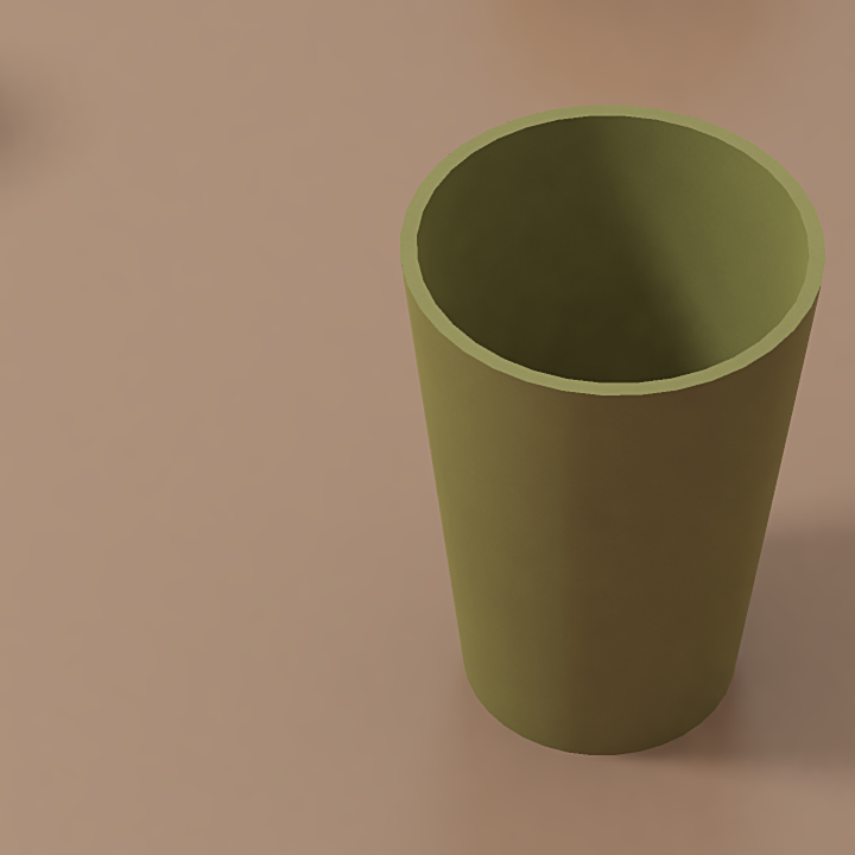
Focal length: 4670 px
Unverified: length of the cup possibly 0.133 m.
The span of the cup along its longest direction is 0.124 m.
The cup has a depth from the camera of 0.83 m.
